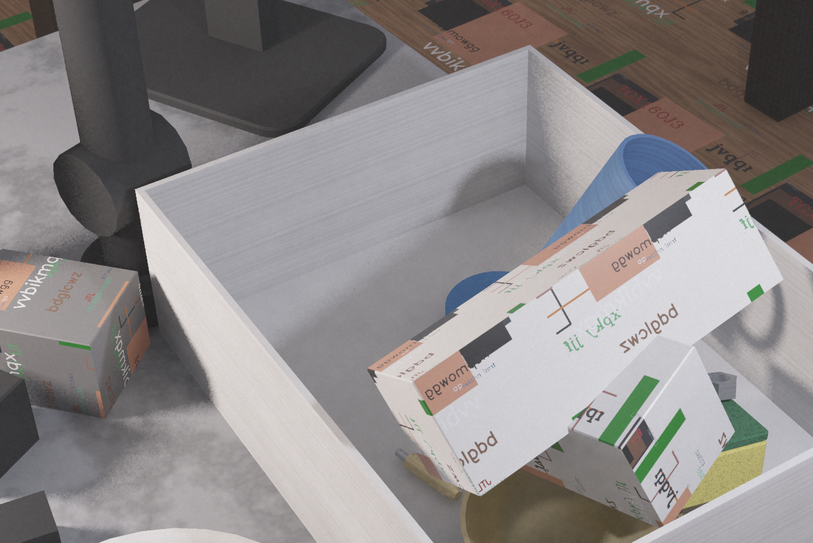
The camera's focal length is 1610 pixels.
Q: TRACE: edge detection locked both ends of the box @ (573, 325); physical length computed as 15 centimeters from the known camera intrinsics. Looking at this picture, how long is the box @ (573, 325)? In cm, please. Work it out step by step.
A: Physical size ≈ 15.0 cm (as stated)
There's nothing to calculate: the length is 15.0 cm.
